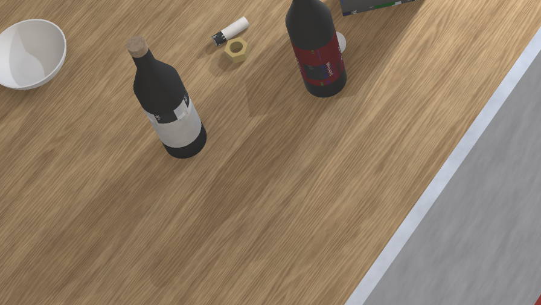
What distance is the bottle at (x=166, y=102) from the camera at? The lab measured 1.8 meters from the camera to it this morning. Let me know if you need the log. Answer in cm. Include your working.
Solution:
Distance from the camera = 180.0 cm (from the question)
Answer: 180.0 cm
